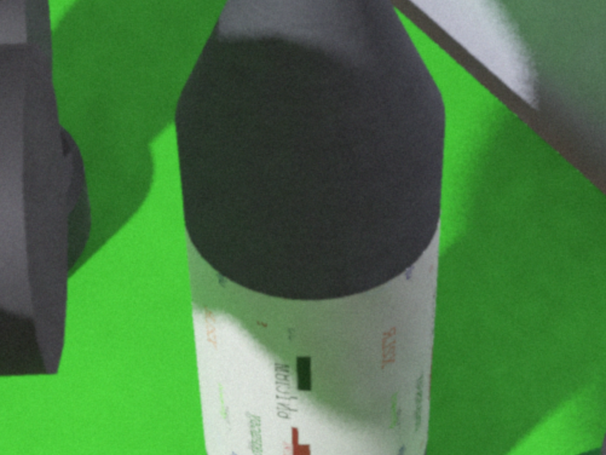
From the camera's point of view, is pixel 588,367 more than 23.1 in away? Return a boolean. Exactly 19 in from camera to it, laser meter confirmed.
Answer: false
